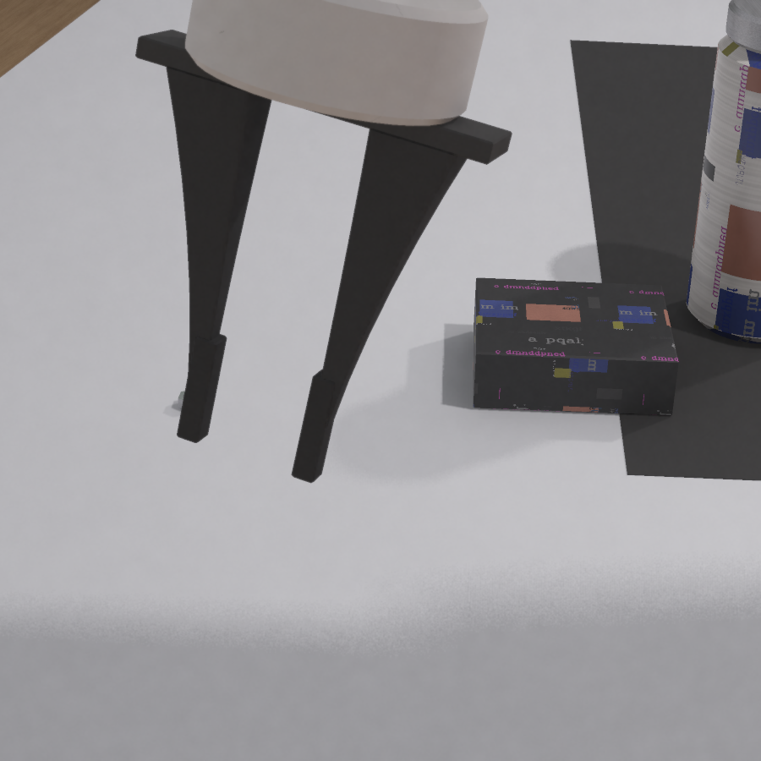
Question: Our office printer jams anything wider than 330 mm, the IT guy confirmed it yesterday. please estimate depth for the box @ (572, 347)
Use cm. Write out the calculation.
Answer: Actual size: about 8.6 cm
Opposite edges: (473, 342), (675, 350)
Size in the image = sqrt((675 - 473)^2 + (350 - 342)^2) = 202 px
Focal length: about 1630 px
Depth = focal length * actual size / size in the image = 1630 * 8.6 / 202 = 69.4 cm
